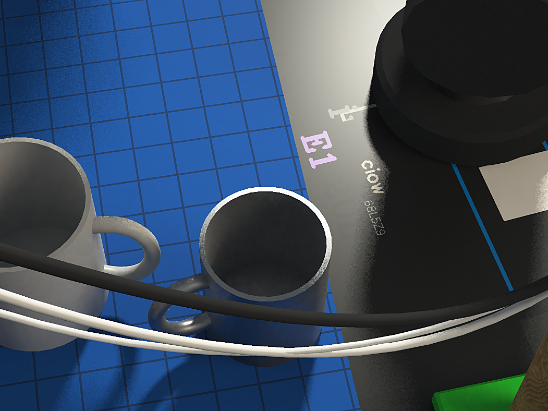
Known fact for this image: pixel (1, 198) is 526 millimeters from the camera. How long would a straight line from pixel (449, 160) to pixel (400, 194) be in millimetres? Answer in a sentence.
It comes to 30 millimeters.
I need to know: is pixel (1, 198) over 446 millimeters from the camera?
Yes.
